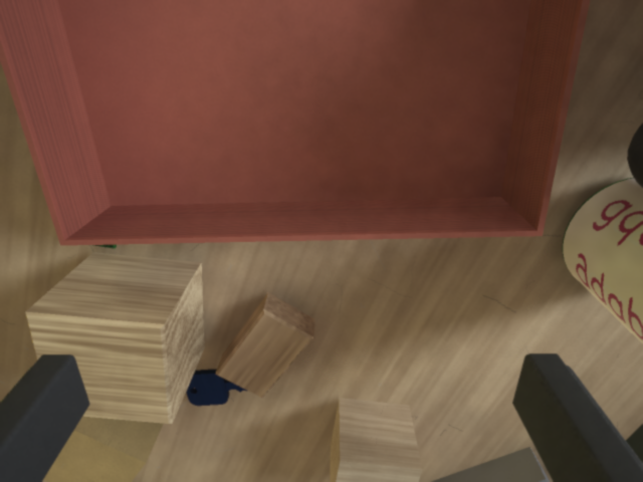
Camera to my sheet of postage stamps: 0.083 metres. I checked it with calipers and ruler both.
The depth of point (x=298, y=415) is 0.239 metres.
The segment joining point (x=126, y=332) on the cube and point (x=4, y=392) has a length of 0.143 metres.
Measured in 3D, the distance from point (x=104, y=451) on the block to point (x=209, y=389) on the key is 0.054 metres.
